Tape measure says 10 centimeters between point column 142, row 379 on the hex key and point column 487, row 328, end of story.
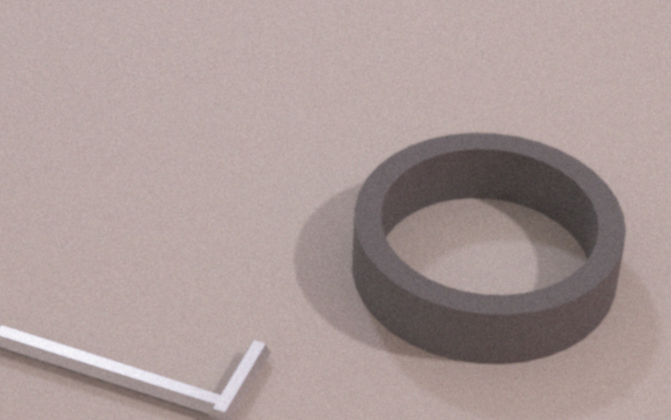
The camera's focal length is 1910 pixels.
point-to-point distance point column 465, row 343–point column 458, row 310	1.3 centimeters
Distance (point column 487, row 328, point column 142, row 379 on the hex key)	10 centimeters
